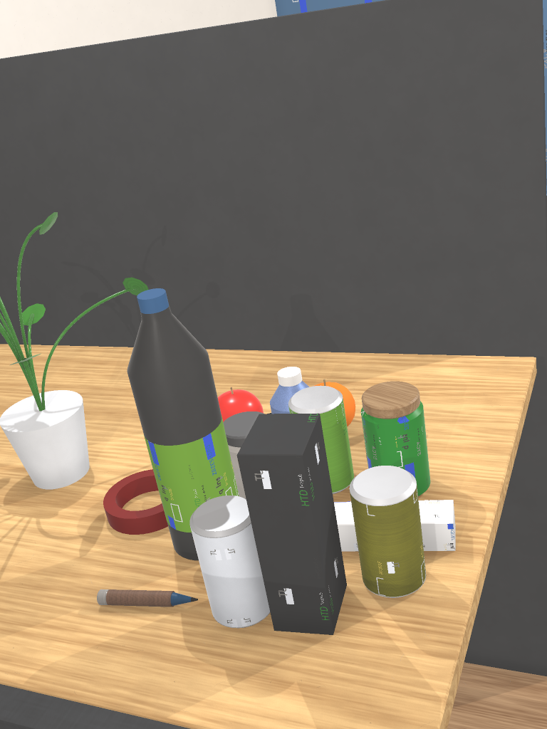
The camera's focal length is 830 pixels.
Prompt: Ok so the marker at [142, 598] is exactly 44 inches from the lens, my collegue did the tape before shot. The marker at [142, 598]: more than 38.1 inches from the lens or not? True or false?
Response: True.

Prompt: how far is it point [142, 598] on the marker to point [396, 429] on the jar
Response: I get 16.5 inches.

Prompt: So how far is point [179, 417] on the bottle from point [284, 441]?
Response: It comes to 8.1 inches.

